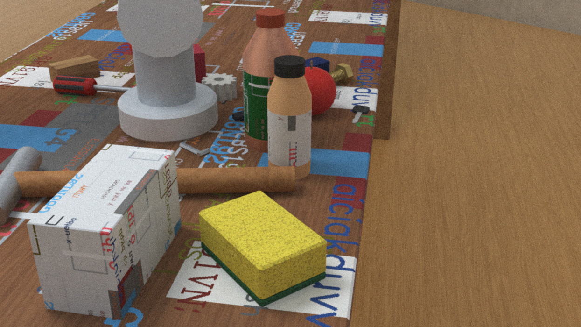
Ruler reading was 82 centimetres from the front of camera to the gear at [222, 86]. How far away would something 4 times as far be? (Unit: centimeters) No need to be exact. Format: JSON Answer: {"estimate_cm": 328}
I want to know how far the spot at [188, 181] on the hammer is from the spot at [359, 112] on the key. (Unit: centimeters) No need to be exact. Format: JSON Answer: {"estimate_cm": 27}
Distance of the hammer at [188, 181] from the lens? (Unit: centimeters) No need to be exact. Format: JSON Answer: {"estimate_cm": 61}
